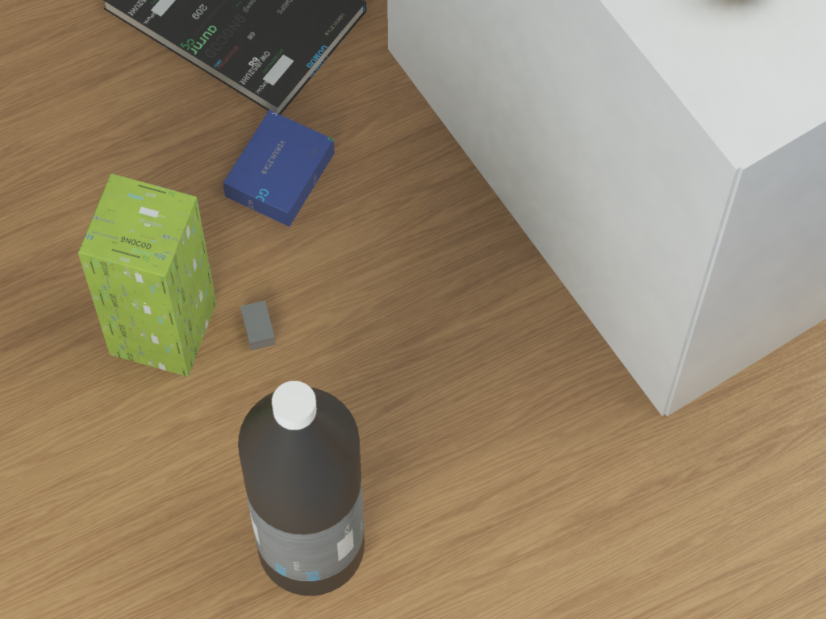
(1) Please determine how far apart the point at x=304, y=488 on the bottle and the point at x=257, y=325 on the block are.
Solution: ~0.33 metres
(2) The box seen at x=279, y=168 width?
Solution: 0.07 metres or so.
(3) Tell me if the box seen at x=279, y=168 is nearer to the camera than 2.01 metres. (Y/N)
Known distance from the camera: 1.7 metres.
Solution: Y
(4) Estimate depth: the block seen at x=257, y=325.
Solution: 1.65 metres.
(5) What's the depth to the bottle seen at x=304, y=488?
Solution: Depth: 1.38 metres.
